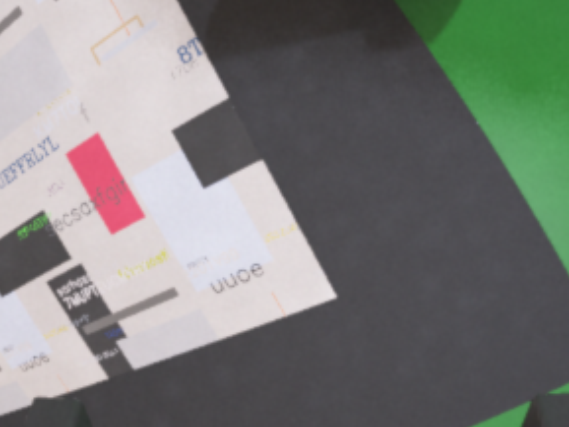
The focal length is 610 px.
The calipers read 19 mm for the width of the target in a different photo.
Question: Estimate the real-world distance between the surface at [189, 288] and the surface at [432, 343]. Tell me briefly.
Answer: It's about 90 mm.

